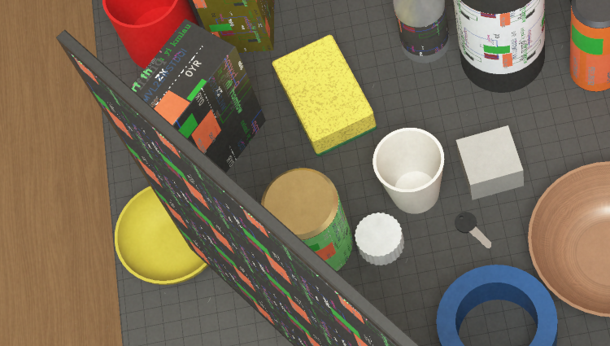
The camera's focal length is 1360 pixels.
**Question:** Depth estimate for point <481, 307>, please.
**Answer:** Somewhere near 132 centimetres.

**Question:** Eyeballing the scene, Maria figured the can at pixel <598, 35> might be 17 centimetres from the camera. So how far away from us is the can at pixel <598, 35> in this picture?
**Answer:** The camera is 129 centimetres from the can at pixel <598, 35>.

